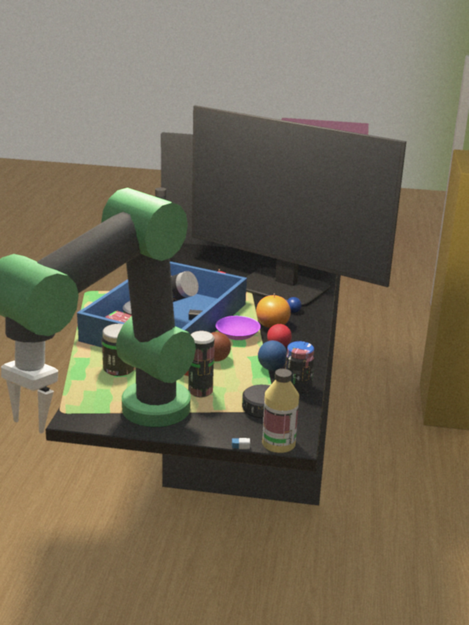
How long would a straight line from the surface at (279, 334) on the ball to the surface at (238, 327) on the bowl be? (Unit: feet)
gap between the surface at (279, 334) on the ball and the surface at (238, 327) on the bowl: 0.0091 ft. It looks closer to 0.5 ft, so I'd double-check that 0.0091 ft.
